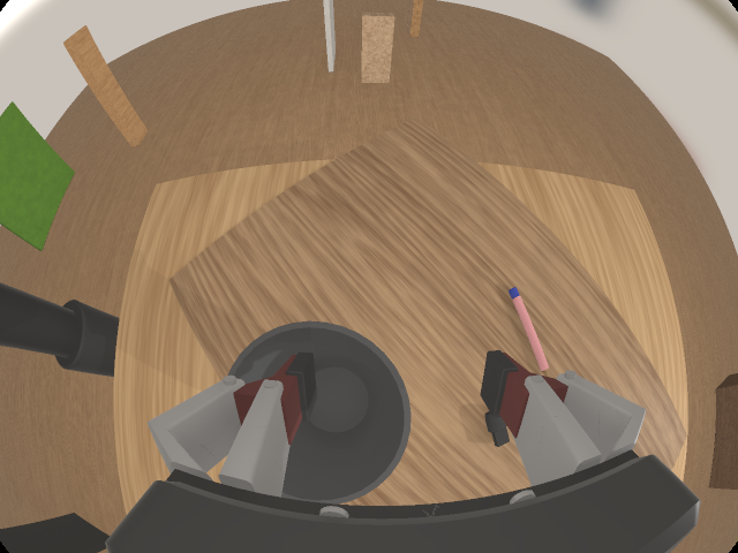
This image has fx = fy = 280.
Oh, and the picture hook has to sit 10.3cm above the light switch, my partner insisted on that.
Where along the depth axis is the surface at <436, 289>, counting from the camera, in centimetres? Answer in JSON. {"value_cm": 25.4}
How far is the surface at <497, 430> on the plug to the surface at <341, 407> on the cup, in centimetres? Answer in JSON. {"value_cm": 13.2}
